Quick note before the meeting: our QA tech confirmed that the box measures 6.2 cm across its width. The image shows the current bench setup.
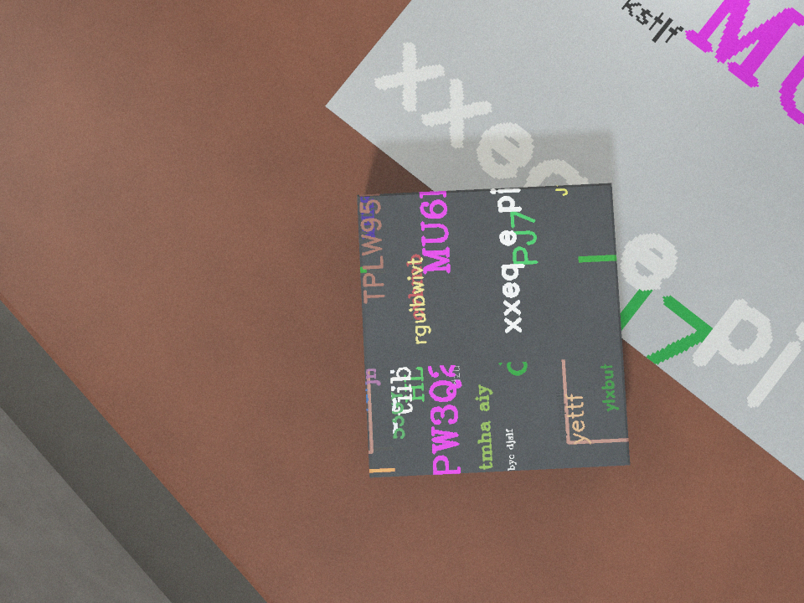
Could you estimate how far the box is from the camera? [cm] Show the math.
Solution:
Physical span ≈ 6.2 cm (given)
Endpoints: (363, 336), (619, 324)
Span in the image = sqrt((619 - 363)^2 + (336 - 324)^2) = 256 px
Focal length ≈ 1150 px
Distance = focal length * physical span / span in the image = 1150 * 6.2 / 256 = 27.9 cm
